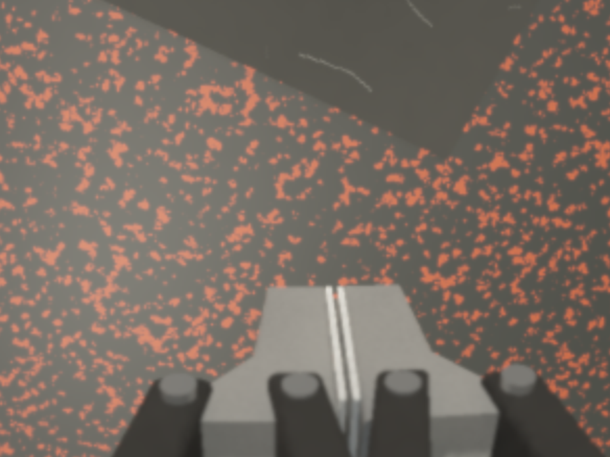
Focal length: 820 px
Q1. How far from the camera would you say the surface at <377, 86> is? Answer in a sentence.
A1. It's roughly 0.329 meters from the lens.

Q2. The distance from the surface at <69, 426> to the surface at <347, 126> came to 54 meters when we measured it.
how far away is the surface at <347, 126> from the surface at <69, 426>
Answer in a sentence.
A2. I think there's been a mix-up: it looks like 0.212 meters, not 54 meters.

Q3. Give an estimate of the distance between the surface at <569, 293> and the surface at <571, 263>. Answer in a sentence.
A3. They're about 0.016 meters apart.

